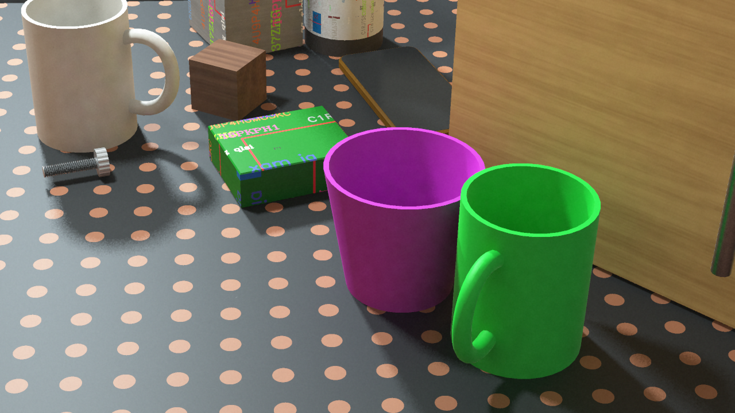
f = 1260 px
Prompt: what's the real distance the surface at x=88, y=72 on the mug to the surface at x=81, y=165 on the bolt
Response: The distance is about 63 mm.

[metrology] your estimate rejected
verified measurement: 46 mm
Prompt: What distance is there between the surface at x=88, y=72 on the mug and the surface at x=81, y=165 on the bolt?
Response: 46 mm, going by the figure you gave.

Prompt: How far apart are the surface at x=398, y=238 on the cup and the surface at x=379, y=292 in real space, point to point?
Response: Straight line: 33 mm.

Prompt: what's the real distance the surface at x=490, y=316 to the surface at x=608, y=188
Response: It comes to 92 mm.

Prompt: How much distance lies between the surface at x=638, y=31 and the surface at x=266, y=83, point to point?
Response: It comes to 250 mm.

